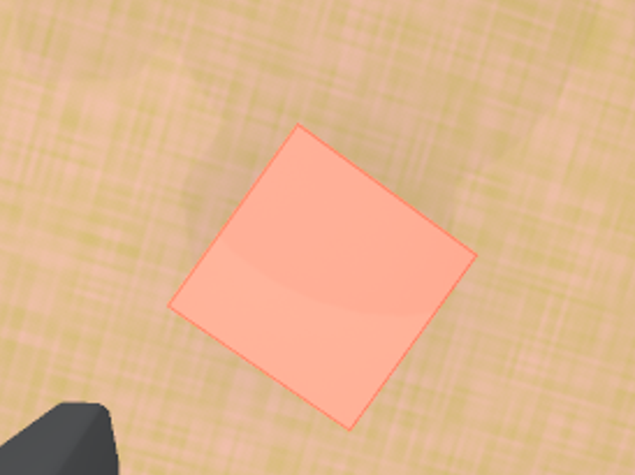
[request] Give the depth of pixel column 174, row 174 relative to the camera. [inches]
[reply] around 10.4in
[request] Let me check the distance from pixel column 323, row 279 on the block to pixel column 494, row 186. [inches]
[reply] around 2.8in
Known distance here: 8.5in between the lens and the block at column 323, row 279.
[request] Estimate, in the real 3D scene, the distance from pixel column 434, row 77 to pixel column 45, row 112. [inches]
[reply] around 4in
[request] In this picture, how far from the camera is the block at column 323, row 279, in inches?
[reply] 8.5in
